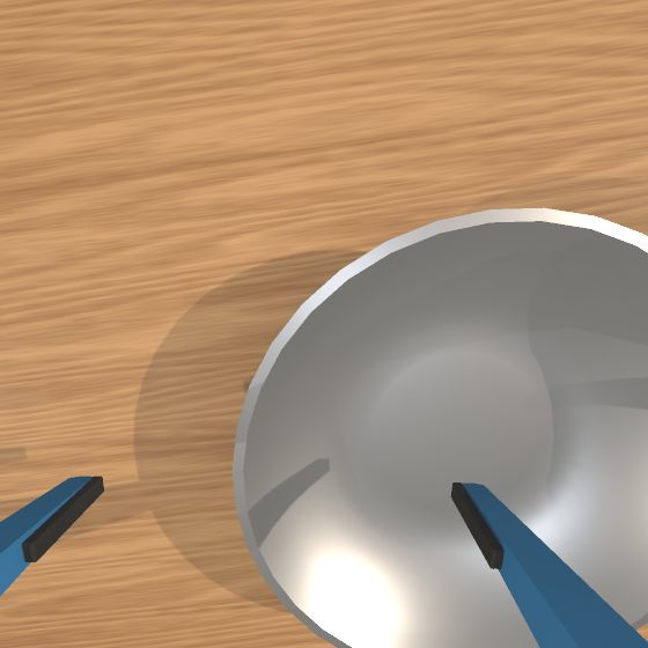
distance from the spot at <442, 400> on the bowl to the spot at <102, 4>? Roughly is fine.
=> roughly 16 centimetres
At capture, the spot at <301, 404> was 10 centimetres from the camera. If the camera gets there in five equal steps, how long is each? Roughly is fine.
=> That comes to 2 centimetres.
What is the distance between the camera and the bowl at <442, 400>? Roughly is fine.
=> 11 centimetres.
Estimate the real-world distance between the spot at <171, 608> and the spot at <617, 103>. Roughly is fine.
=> It comes to 25 centimetres.
